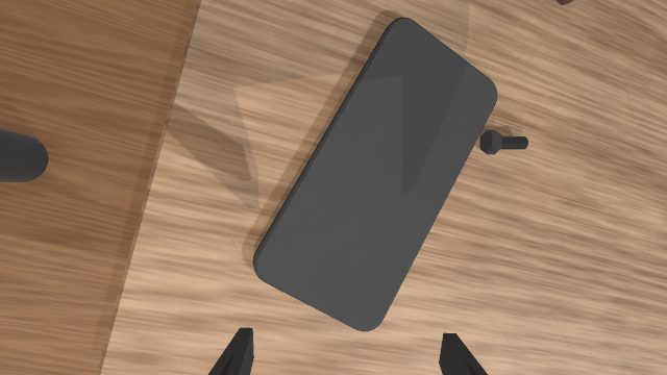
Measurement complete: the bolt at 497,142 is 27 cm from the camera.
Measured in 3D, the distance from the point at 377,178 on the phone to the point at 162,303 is 15 cm.
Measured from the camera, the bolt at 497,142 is 27 cm away.
